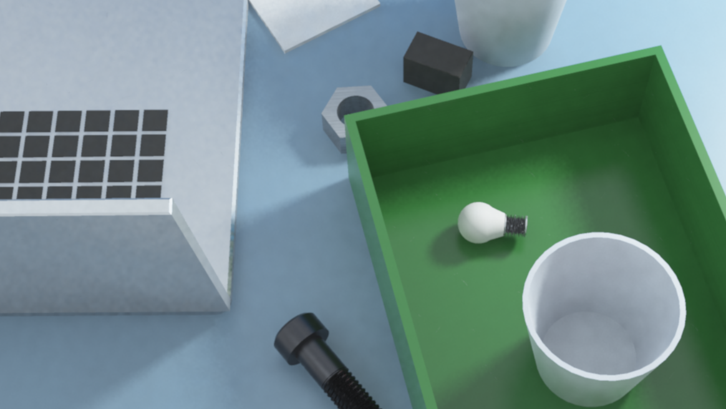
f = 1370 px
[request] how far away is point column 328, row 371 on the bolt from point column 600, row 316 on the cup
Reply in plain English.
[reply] It comes to 16.9 centimetres.
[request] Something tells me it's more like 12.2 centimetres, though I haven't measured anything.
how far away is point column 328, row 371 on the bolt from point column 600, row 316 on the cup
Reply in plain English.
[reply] Close to 16.9 centimetres.
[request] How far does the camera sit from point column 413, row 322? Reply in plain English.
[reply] It's roughly 83.3 centimetres from the lens.
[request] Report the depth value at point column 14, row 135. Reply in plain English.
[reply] I'd estimate 89.4 centimetres.
